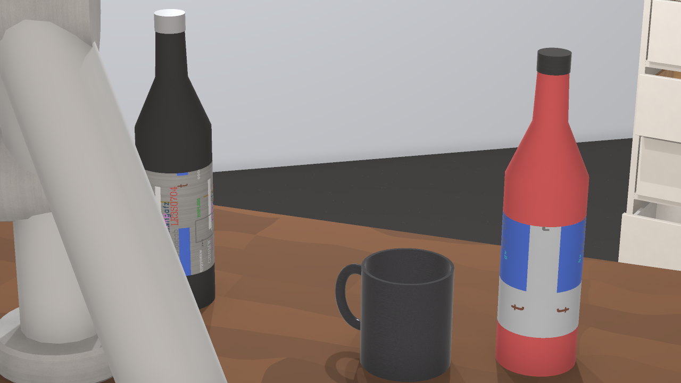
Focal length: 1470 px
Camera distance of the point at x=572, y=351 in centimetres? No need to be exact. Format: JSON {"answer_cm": 138}
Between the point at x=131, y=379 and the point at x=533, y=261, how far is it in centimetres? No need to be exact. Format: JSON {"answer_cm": 42}
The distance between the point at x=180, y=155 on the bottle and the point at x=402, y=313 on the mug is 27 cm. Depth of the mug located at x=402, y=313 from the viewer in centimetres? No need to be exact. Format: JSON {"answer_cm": 131}
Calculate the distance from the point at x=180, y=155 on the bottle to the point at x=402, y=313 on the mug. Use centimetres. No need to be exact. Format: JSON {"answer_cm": 27}
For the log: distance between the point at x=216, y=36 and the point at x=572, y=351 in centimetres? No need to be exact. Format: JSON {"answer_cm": 298}
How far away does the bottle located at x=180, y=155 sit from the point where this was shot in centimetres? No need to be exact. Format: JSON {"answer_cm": 140}
